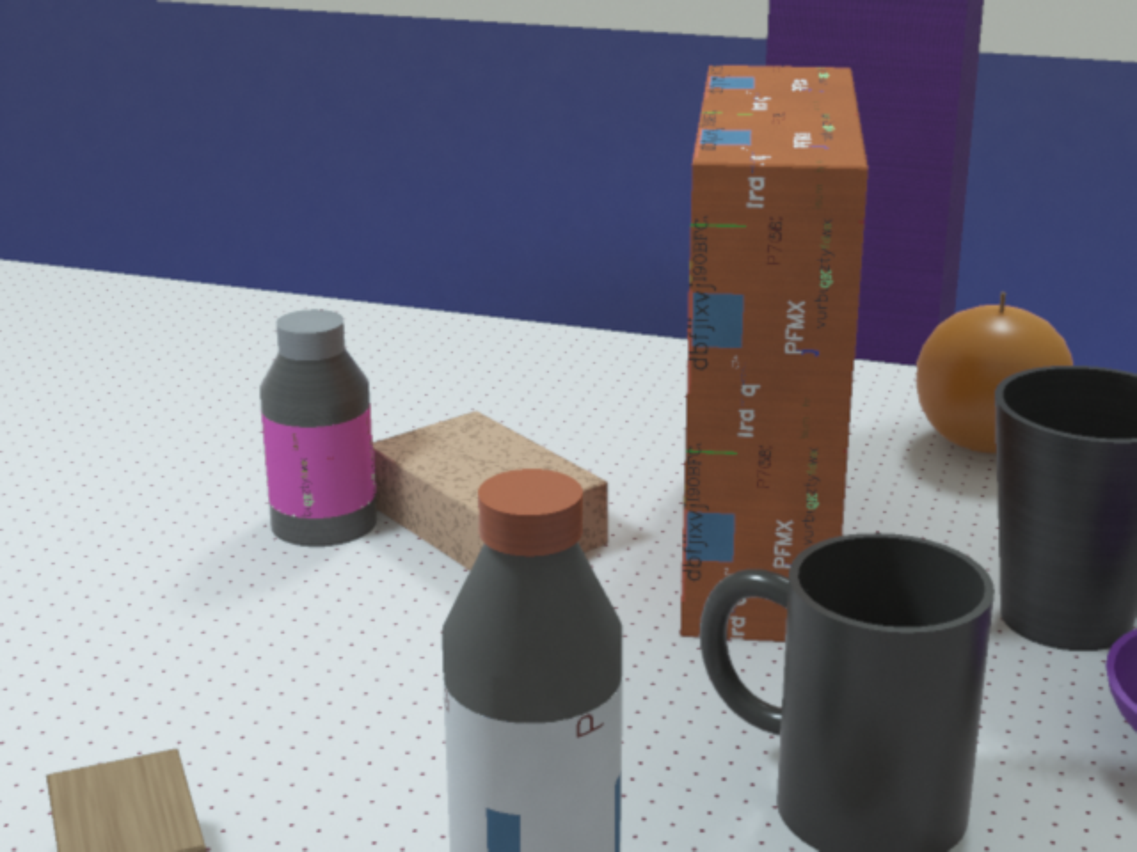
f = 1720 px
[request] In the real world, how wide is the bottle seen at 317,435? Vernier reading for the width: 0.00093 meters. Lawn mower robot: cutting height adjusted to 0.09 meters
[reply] That 0.00093 meters doesn't fit this picture. I'd estimate 0.047 meters.
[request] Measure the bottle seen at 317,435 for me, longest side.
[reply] ~0.107 meters
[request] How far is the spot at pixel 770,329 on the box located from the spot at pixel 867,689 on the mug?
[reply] ~0.158 meters
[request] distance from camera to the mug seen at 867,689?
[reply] ~0.547 meters
